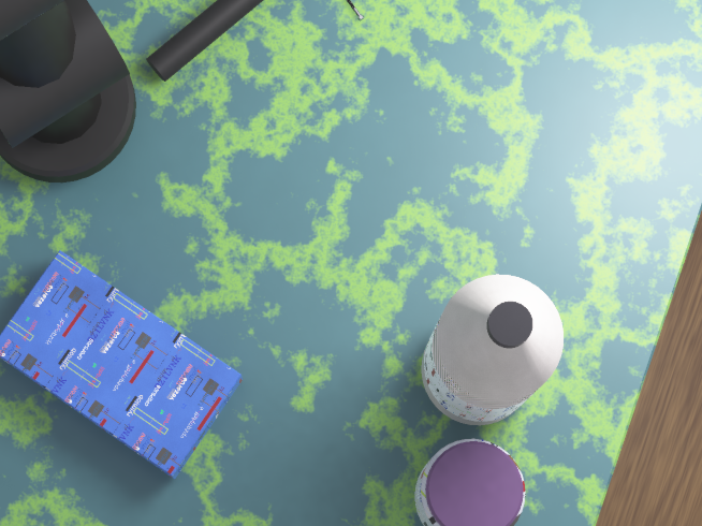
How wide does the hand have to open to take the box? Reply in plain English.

I'd put it at 0.1 metres.

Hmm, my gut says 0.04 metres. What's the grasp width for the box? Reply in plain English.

I'd put it at 0.1 metres.

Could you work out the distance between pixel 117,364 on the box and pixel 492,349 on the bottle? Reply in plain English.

Estimated: 0.36 metres.

